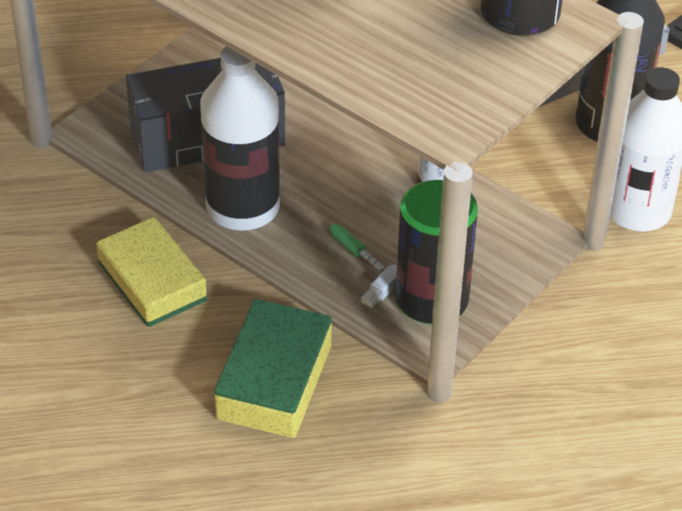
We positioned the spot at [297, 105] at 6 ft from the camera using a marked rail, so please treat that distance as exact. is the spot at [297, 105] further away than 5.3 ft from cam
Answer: yes
